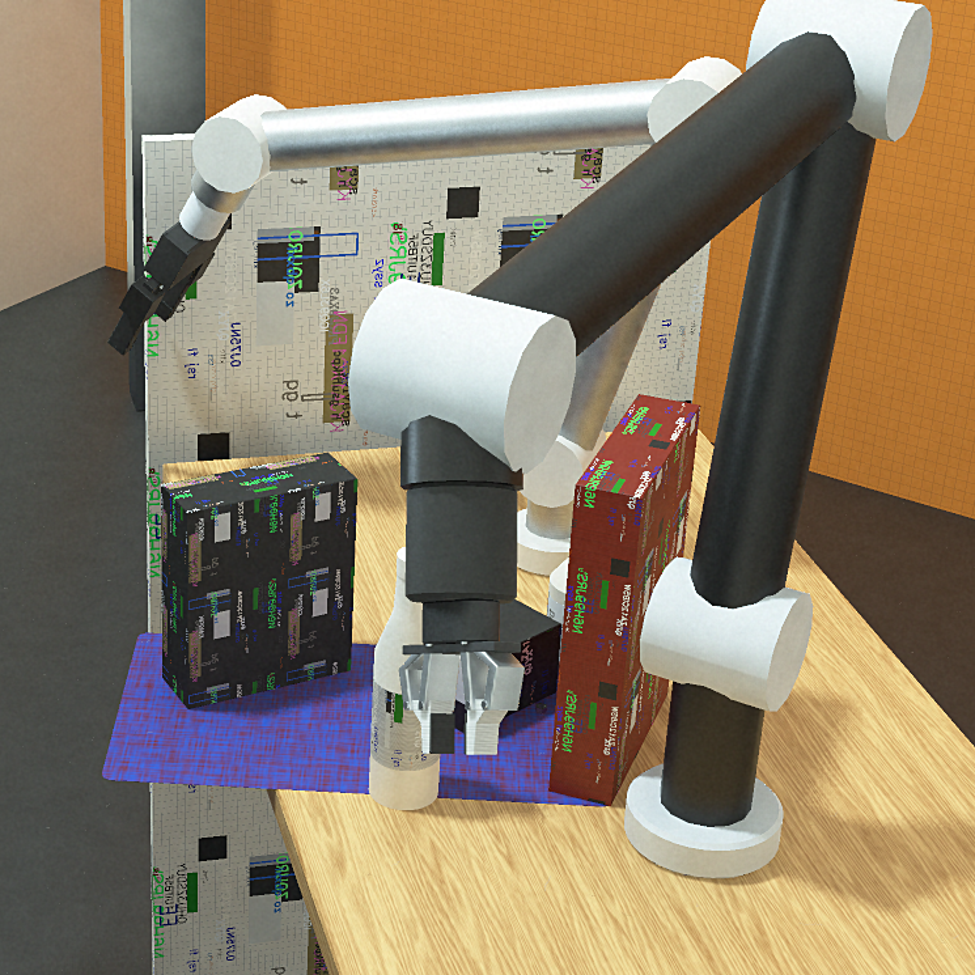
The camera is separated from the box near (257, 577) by 6.4 ft.
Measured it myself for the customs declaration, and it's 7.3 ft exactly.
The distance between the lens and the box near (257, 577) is 7.3 ft.
